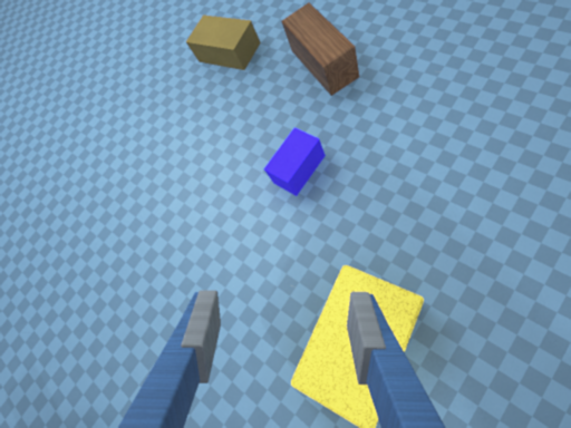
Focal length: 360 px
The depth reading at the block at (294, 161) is 310 millimeters.
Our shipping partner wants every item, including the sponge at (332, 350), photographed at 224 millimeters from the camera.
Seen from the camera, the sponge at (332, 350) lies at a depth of 243 millimeters.
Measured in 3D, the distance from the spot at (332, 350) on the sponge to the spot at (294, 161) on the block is 155 millimeters.
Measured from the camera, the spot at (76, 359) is 332 millimeters away.
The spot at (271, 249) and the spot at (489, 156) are 195 millimeters apart.
